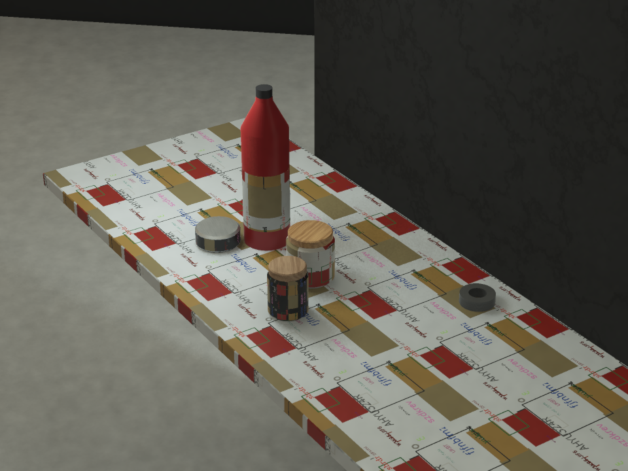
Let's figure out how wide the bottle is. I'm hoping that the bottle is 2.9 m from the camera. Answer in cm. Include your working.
Depth ~ 251.2 cm
Opposite edges: (241, 168), (289, 166)
Size in the image = sqrt((289 - 241)**2 + (168 - 166)**2) = 48 px
Focal length ~ 1380 px
Actual size = depth * size in the image / focal length = 251.2 * 48 / 1380 = 8.7 cm
